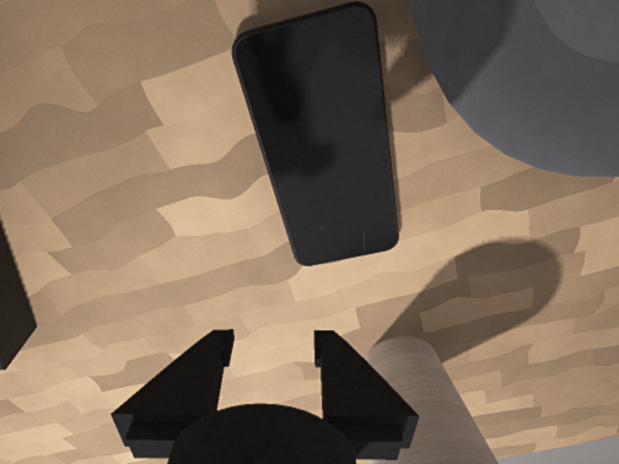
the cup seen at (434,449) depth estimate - 217 mm
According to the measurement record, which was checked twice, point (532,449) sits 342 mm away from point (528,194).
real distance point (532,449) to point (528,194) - 342 mm
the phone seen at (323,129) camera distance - 192 mm
